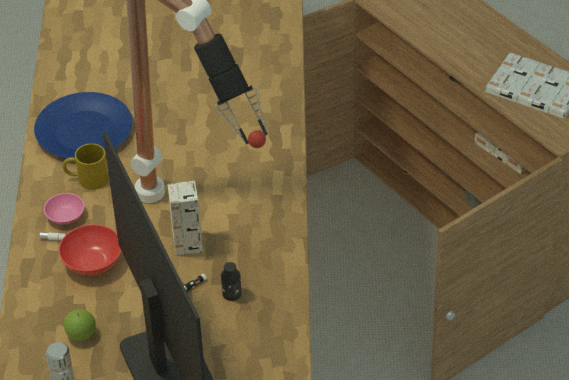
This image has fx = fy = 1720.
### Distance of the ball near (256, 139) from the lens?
4.04 meters

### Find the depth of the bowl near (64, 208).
4.41 meters

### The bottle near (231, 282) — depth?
4.13 meters

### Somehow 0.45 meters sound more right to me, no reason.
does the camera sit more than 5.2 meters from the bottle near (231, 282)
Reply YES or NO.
NO

